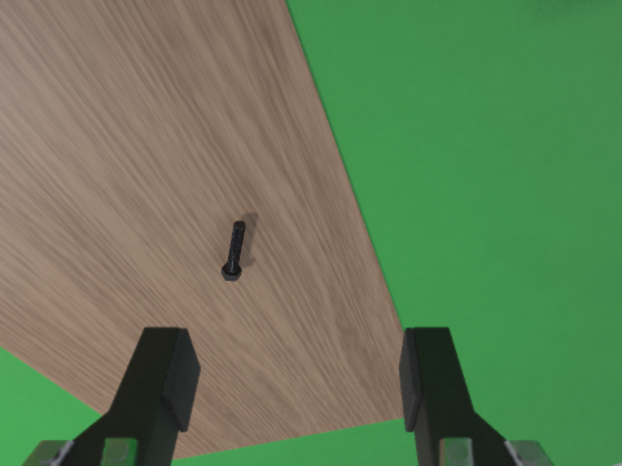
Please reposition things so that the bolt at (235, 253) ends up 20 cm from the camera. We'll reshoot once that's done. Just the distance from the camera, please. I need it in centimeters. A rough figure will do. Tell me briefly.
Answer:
The depth at the bolt at (235, 253) is 25 cm.
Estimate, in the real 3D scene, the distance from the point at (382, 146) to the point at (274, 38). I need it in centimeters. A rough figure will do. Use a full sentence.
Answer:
Going straight from the point at (382, 146) to the point at (274, 38) covers 7 cm.
